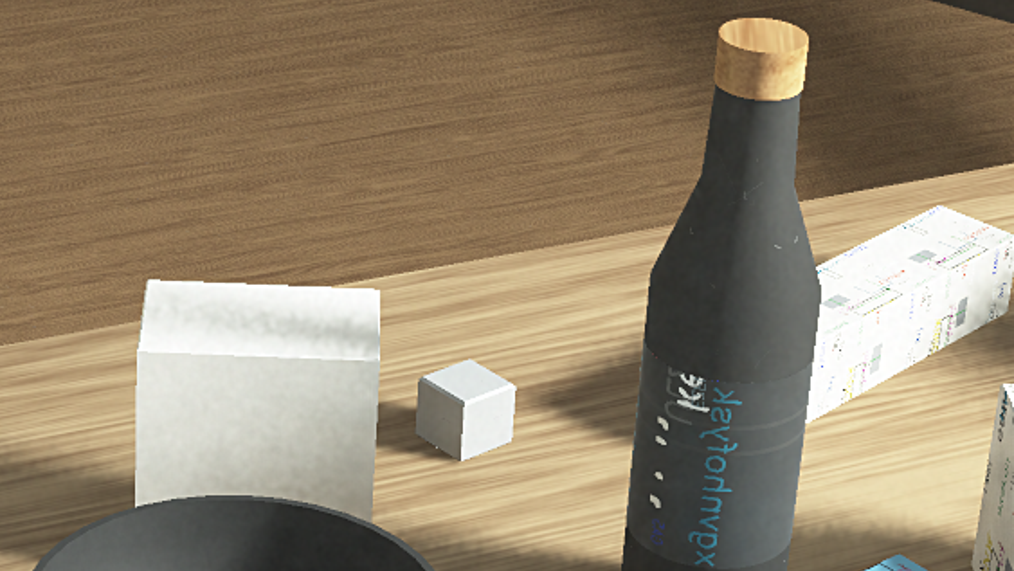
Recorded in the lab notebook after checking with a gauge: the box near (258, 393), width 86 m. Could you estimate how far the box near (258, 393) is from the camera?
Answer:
1157 millimeters
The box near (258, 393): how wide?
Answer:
That 86 m doesn't fit this picture. I'd estimate 86 millimeters.
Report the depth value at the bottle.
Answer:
1106 millimeters
